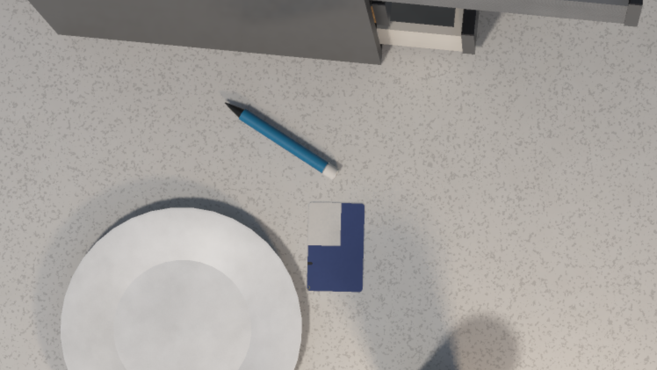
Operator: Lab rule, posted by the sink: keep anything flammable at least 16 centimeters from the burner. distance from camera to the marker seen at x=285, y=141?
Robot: about 387 centimeters
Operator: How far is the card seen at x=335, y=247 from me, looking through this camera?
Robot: about 387 centimeters
